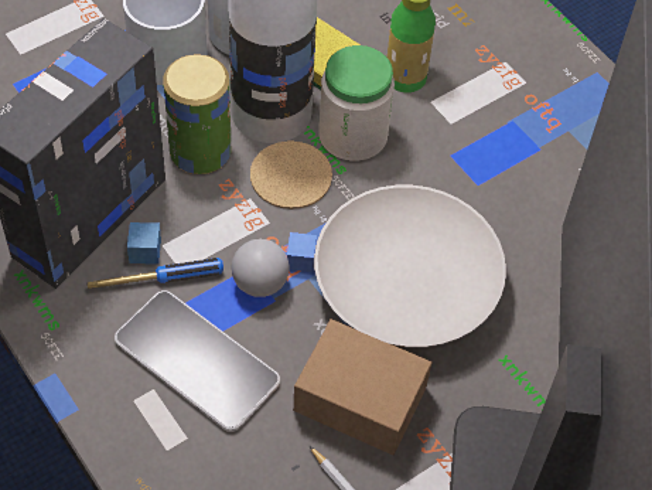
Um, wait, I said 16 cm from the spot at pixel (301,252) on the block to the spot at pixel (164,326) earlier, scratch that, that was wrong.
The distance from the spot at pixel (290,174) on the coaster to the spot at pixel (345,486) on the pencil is 35 cm.
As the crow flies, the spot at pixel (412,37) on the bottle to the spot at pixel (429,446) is 43 cm.
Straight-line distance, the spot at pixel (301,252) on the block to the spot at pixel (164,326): 15 cm.
